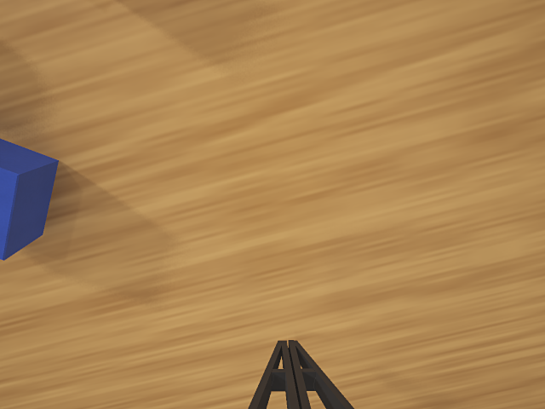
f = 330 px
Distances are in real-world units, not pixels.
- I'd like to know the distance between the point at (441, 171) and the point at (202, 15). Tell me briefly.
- Close to 115 millimeters.
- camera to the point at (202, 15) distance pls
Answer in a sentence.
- It's about 121 millimeters away.
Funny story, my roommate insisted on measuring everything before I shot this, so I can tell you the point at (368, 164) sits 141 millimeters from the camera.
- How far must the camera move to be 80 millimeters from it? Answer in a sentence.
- Going by the figure you gave, it's 61 millimeters.
